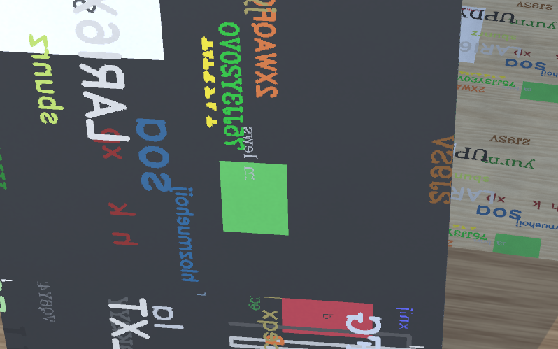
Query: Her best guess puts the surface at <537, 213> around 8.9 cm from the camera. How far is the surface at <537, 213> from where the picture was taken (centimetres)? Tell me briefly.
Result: The surface at <537, 213> is at a depth of 166.8 cm.
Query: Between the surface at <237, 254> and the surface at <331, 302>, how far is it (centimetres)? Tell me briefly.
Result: Taking depth into account, the surface at <331, 302> and the surface at <237, 254> are 2.2 cm apart.
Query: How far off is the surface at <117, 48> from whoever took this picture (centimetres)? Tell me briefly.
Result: The surface at <117, 48> has a depth from the camera of 31.3 cm.
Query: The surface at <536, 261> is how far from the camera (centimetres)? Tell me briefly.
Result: The camera sees the surface at <536, 261> at a depth of 45.5 cm.
